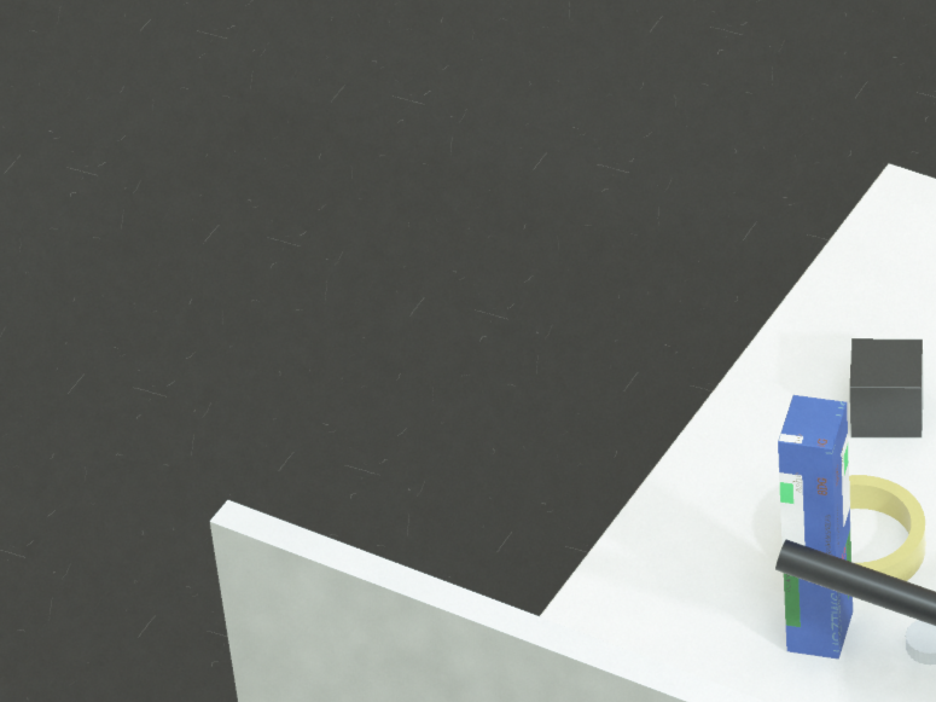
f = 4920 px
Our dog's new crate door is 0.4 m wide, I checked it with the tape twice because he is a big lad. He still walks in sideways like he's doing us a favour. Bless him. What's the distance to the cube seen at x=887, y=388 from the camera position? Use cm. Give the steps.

Physical span ≈ 5.2 cm
Edge pixels: (849, 388), (923, 388)
Span in the image = 923 - 849 = 74 px
Distance = focal length × physical span / span in the image = 4920 × 5.2 / 74 = 345.7 cm
